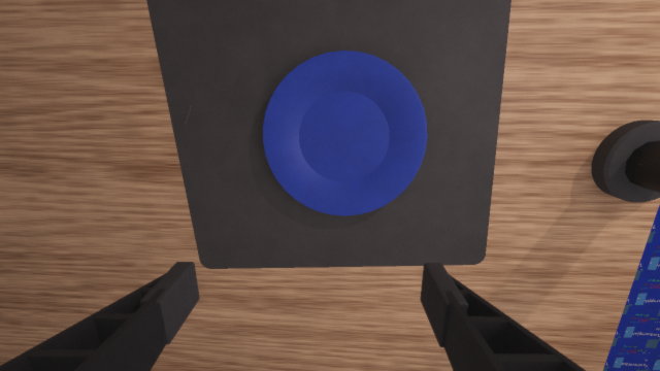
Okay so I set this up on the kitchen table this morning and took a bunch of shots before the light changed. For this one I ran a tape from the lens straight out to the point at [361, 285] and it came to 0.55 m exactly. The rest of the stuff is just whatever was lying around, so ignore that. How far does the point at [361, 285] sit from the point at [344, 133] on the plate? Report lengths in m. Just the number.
0.28
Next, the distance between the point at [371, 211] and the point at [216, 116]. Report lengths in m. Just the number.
0.3
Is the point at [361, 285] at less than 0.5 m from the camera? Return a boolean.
False
